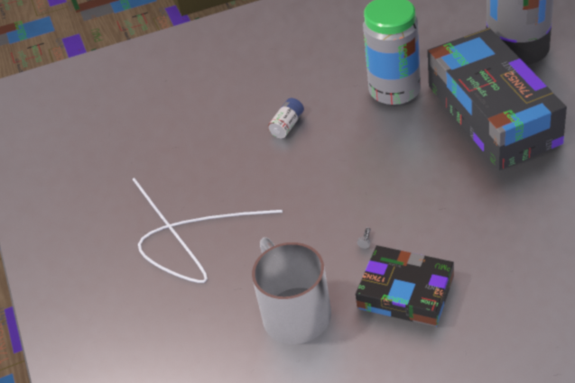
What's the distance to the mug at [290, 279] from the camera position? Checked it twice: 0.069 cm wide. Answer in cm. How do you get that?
0.069 cm can't be right, so I'll go by the picture.
Actual size ≈ 6.9 cm
Endpoints: (256, 294), (326, 283)
Apparent size = √((326 − 256)² + (294 − 283)²) = 71 px
Focal length ≈ 980 px
Depth = focal length × actual size / apparent size = 980 × 6.9 / 71 = 95.2 cm
